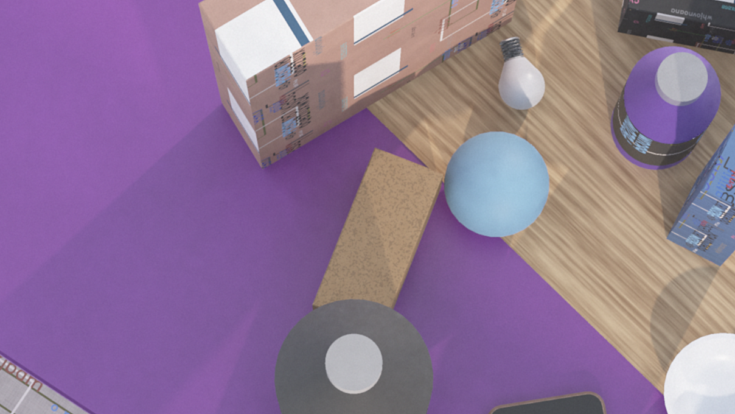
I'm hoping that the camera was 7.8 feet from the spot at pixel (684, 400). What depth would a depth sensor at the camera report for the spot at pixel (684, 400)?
5.7 feet
